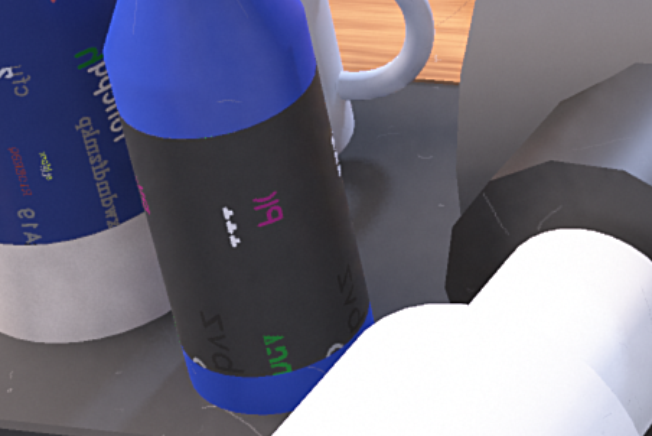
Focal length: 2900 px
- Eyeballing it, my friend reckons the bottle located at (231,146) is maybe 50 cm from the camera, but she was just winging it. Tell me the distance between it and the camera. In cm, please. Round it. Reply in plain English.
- About 85 cm.
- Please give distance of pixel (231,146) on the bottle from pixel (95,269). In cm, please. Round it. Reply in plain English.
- 11 cm
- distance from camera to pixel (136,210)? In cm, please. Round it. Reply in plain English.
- It's about 93 cm away.
